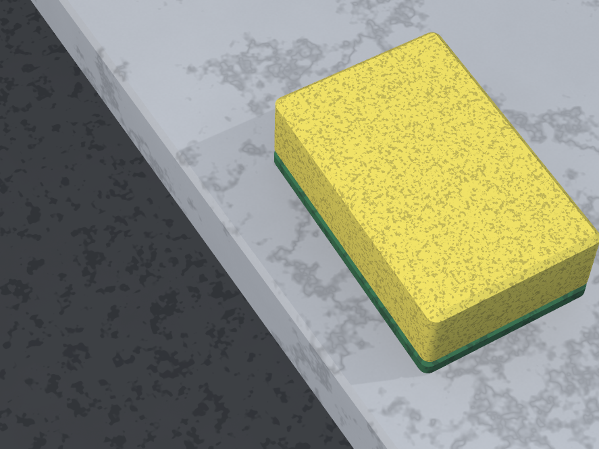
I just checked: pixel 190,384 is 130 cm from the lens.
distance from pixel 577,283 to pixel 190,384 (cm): 84.4
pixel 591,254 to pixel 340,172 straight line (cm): 7.2
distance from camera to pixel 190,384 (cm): 130
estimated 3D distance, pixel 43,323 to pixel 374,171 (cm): 88.5
